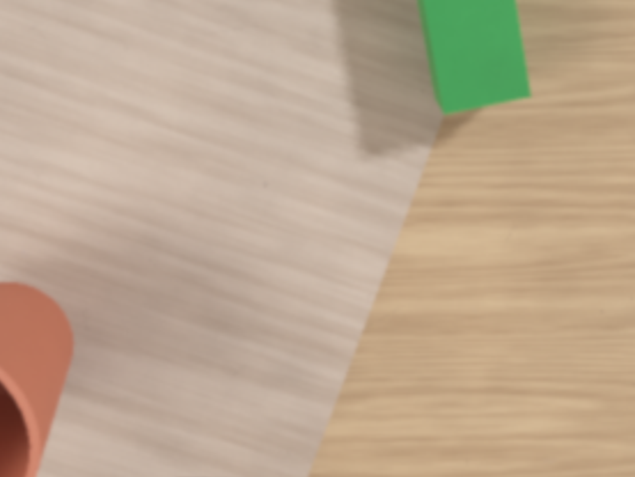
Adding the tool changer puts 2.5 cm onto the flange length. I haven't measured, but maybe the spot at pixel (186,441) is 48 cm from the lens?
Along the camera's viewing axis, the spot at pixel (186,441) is 44 cm out.
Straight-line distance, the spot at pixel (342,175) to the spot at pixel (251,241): 4 cm.
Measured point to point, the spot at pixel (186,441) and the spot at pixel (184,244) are 8 cm apart.
